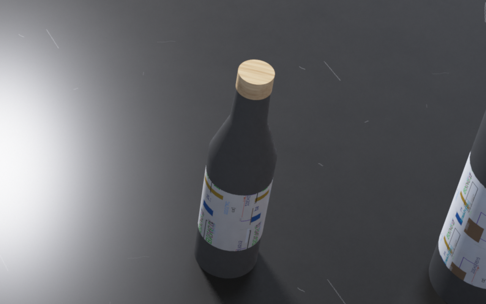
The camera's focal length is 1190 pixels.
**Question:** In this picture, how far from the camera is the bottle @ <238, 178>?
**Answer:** 39.9 inches

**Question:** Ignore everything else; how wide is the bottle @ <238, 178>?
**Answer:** 2.3 inches

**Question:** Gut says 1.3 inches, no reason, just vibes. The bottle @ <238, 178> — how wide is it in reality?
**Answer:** 2.3 inches

